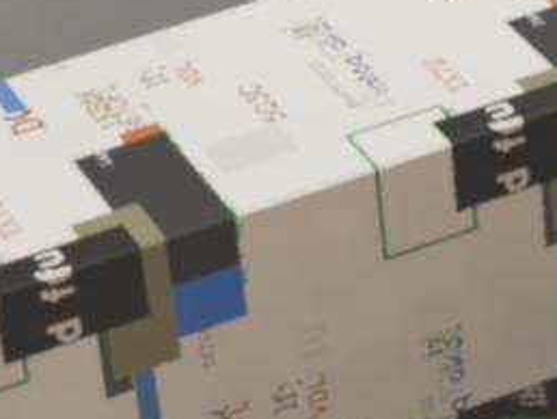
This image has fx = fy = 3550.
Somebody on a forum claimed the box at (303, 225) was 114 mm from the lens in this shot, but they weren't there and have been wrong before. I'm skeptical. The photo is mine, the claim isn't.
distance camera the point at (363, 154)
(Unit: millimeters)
759 mm.
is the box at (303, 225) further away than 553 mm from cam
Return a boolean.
True
